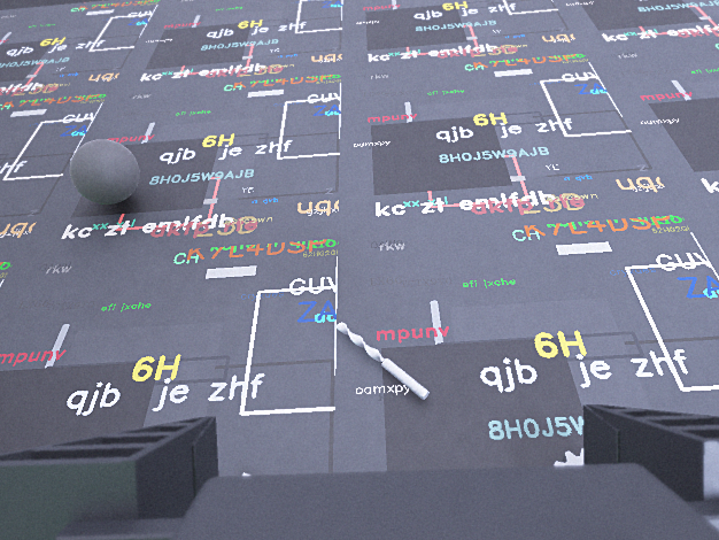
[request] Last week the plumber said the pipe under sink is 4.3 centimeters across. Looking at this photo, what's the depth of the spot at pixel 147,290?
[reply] 31.3 centimeters.
